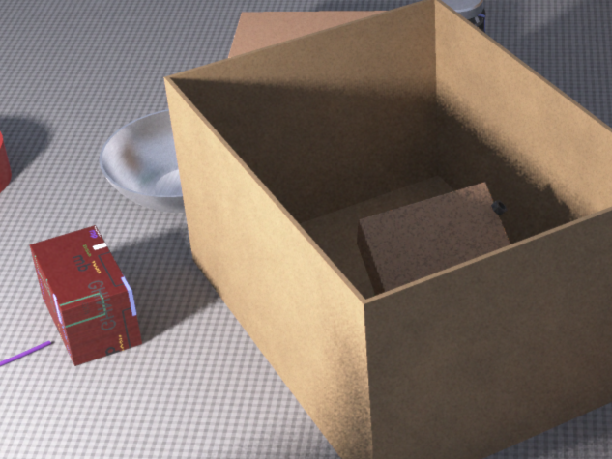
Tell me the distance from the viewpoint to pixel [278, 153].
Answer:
143 cm or so.
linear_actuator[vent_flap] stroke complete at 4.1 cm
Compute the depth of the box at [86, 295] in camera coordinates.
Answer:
It's roughly 131 cm from the lens.
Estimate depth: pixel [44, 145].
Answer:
Estimated at 166.3 cm.
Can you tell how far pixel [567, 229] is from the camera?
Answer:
The depth is 109.1 cm.
